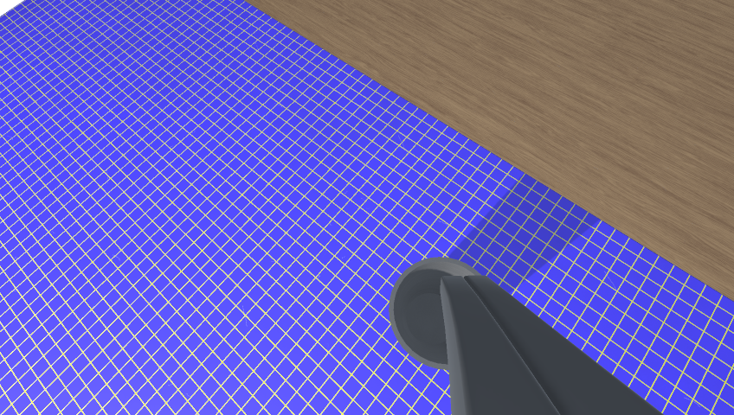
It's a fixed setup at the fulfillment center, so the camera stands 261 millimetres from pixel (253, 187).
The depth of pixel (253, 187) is 261 millimetres.
